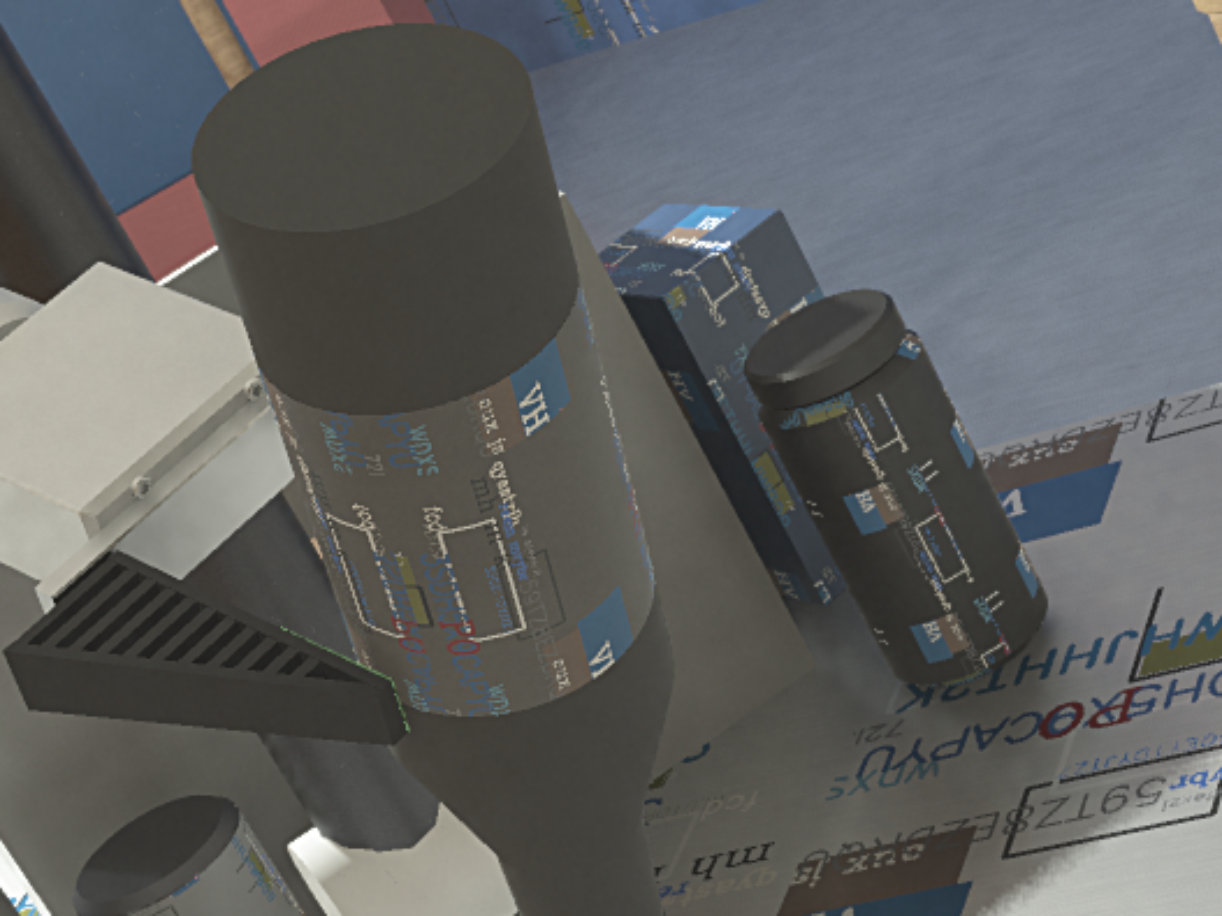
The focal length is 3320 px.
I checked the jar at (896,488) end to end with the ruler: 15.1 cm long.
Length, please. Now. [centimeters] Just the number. 15.1
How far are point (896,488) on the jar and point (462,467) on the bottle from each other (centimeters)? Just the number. 63.4
